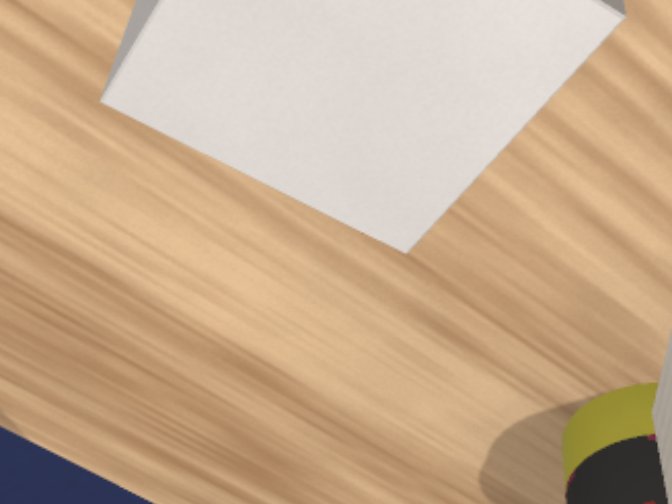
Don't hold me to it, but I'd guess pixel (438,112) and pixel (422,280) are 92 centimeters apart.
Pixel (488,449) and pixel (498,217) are 7.8 centimeters apart.
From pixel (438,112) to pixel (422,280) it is 9.9 centimeters.
